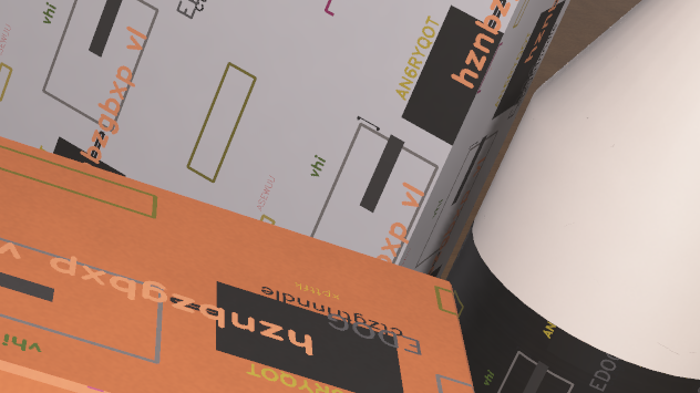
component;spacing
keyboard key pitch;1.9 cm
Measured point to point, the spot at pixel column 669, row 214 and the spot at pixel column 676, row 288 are 1.8 cm apart.
